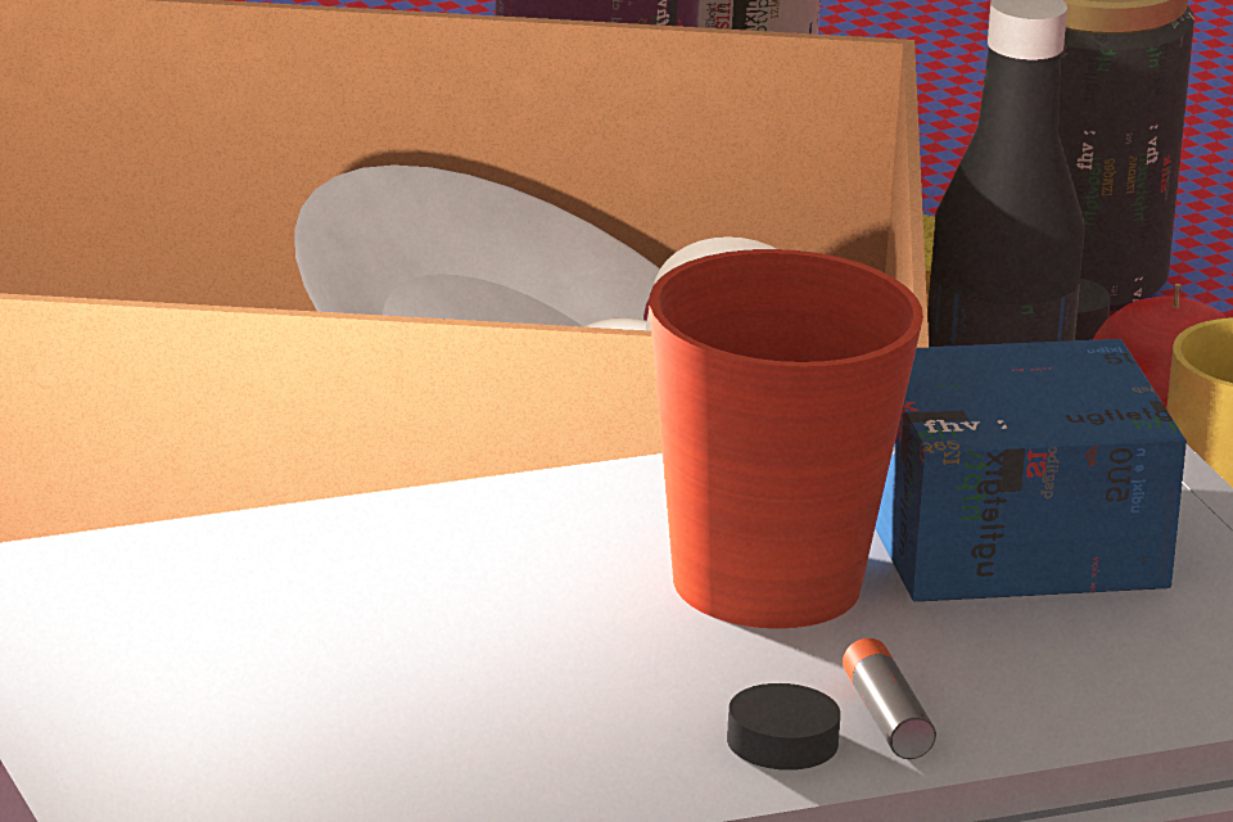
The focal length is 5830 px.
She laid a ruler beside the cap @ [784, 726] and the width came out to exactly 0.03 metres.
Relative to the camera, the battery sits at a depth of 1.6 metres.
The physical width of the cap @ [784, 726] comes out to 0.03 metres.
